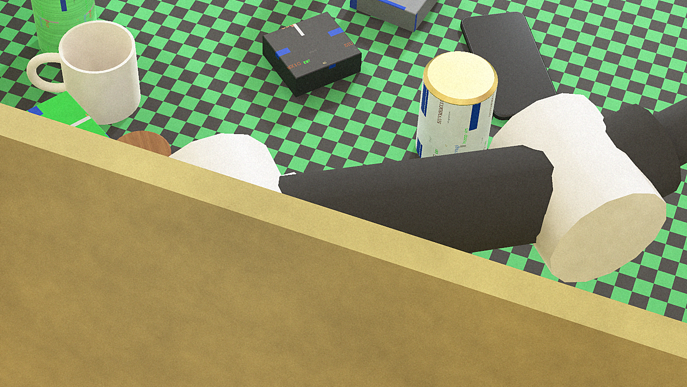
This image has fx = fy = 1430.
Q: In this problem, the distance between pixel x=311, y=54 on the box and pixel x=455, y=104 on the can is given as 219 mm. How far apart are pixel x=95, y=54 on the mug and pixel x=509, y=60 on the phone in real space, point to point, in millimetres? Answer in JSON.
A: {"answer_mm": 461}
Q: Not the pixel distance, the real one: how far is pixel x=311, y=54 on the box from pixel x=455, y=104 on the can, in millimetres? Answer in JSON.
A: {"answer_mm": 219}
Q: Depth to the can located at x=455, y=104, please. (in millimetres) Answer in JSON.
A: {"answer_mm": 1423}
